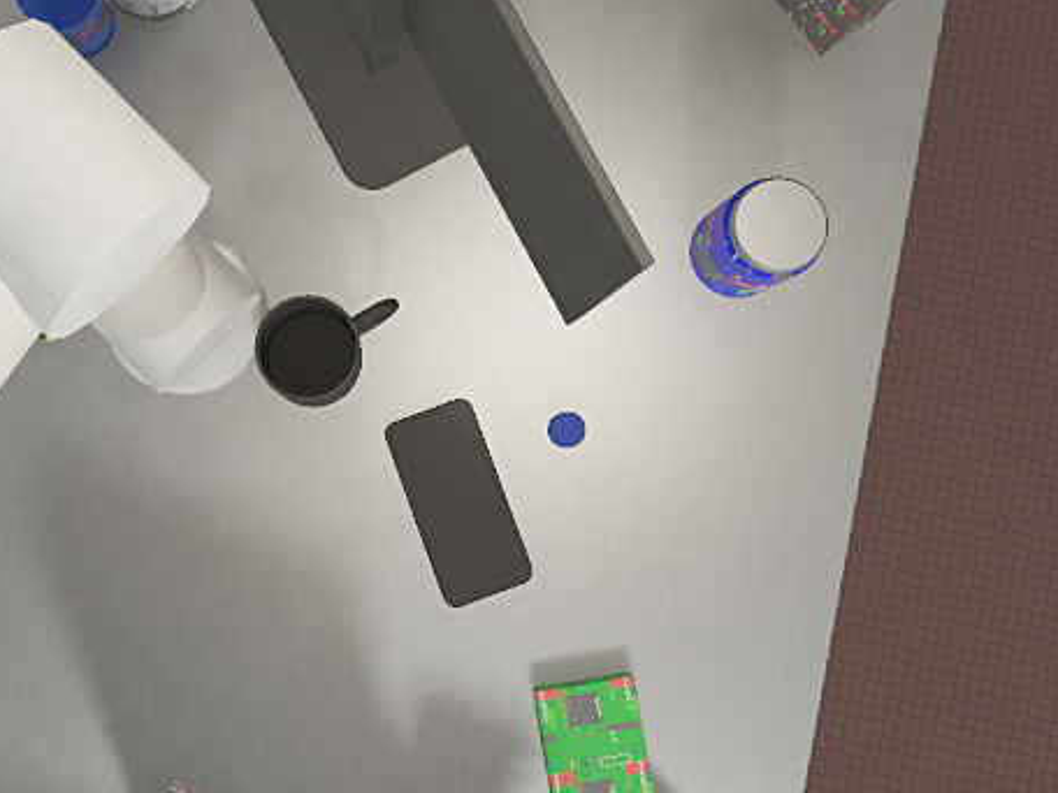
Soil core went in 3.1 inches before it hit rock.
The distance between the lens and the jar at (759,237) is 44.6 inches.
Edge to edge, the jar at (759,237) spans 2.7 inches.
